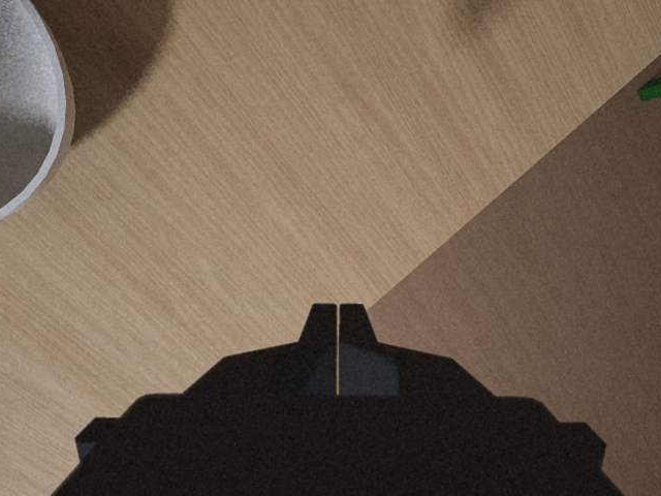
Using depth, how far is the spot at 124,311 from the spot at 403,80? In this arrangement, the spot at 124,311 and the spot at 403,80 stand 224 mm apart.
224 mm

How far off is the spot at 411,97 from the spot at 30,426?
311 mm

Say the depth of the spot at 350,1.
195 mm

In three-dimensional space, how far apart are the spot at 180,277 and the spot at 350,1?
194 mm

